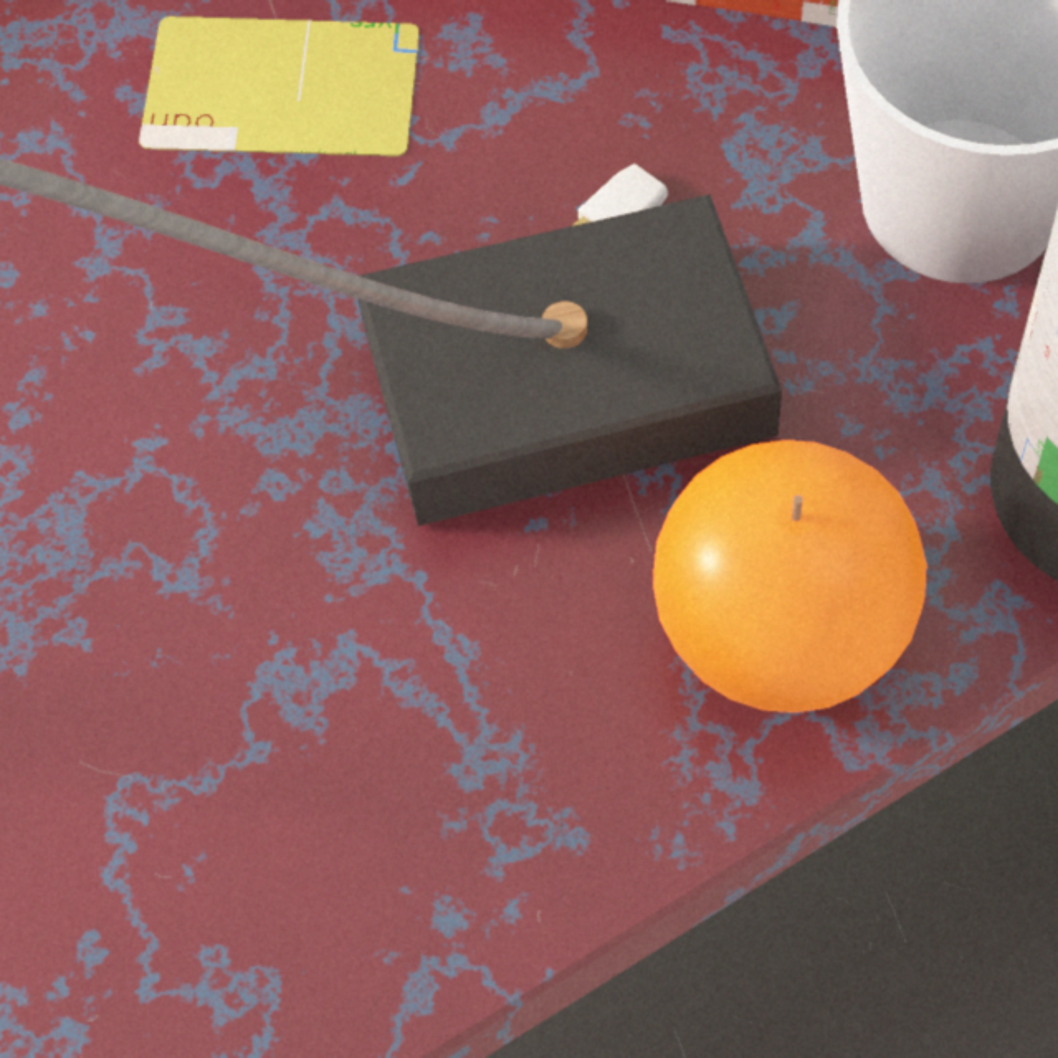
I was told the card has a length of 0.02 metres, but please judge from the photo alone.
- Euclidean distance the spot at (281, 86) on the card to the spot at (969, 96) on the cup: 0.225 metres.
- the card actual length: 0.086 metres.
